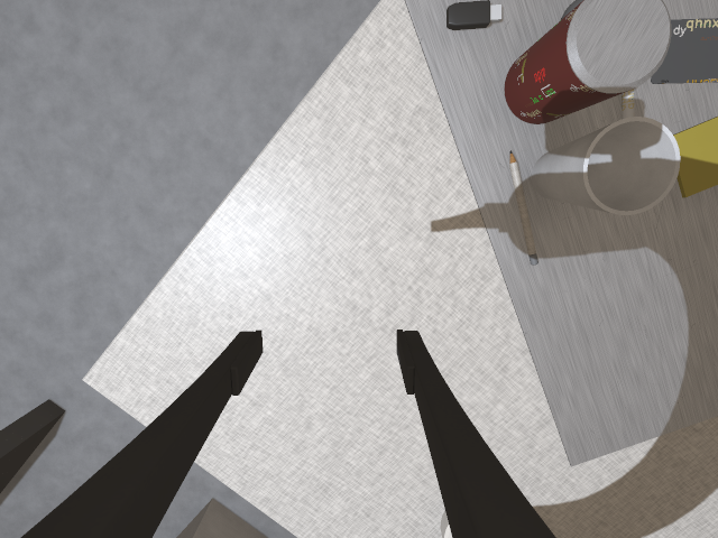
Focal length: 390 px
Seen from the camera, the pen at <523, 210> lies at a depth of 38.1 cm.
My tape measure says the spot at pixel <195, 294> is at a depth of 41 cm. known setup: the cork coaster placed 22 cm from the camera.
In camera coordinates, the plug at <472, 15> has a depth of 34.6 cm.
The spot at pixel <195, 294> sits 41 cm from the camera.
